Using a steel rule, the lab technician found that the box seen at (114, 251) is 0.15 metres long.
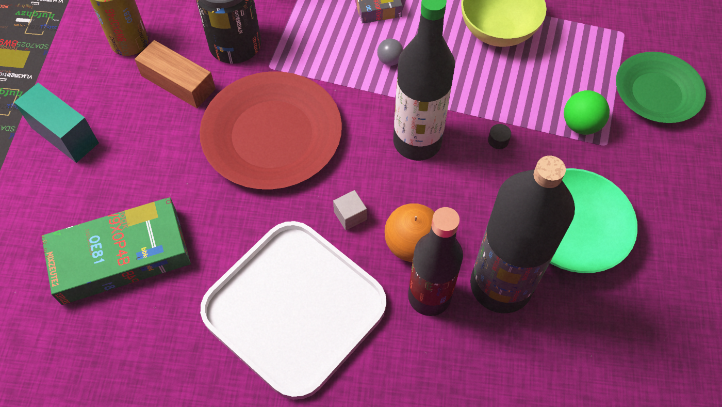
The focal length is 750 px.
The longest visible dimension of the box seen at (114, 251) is 0.15 metres.
